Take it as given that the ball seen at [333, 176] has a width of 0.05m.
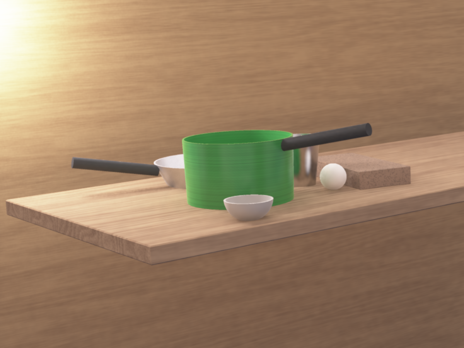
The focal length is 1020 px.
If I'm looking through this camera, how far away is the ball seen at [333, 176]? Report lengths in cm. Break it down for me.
Actual span = 5.0 cm (from the question)
Opposite edges: (319, 176), (346, 176)
Apparent span = 346 - 319 = 27 px
Distance = focal length * actual span / apparent span = 1020 * 5.0 / 27 = 188.9 cm
